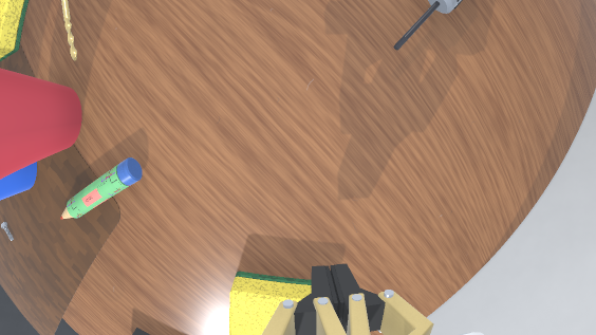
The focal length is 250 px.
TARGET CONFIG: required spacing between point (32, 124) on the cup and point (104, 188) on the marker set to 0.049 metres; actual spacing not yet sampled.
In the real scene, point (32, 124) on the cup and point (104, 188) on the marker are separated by 0.068 metres, point to point.
